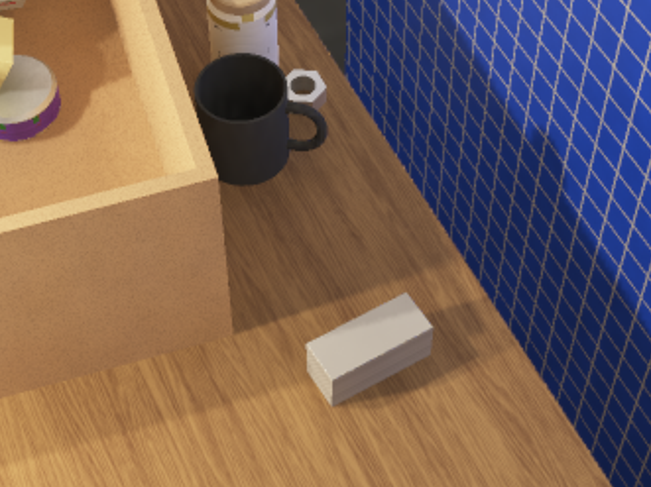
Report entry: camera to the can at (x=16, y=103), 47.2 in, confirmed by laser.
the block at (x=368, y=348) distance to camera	41.7 in.
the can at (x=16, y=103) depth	47.2 in.
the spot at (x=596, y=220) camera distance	55.3 in.
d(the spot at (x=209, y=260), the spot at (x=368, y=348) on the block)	5.3 in.
